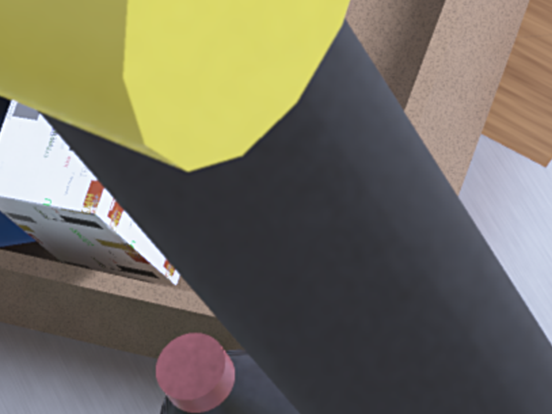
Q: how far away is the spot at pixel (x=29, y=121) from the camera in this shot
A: 1401 mm.
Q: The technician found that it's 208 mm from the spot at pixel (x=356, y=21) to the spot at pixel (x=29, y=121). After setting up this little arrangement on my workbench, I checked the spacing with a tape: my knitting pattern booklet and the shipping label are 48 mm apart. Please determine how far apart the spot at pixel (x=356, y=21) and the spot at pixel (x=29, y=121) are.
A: 208 mm.
